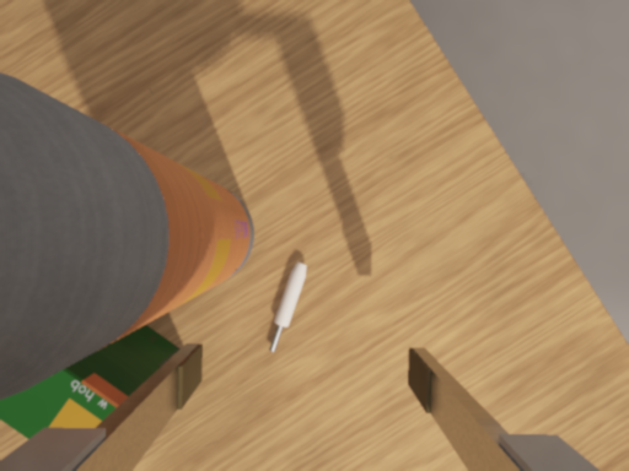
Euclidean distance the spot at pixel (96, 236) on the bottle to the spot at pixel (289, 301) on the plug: 0.146 m
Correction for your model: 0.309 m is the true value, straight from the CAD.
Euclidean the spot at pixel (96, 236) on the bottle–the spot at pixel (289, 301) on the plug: 0.309 m
